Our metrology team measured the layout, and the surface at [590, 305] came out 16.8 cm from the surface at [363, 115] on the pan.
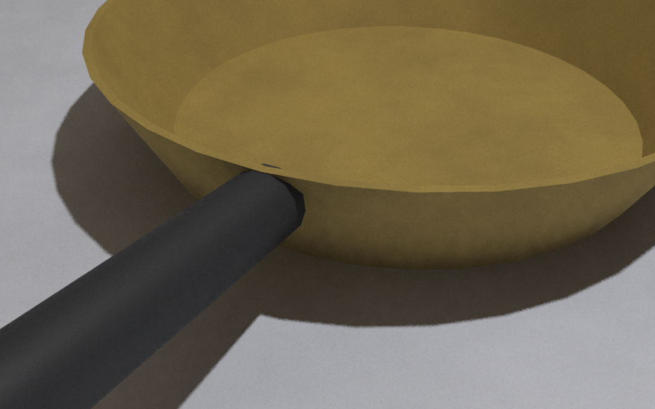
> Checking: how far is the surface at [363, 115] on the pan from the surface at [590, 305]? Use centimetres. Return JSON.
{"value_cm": 16.8}
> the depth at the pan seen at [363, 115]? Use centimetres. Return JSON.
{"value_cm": 42.7}
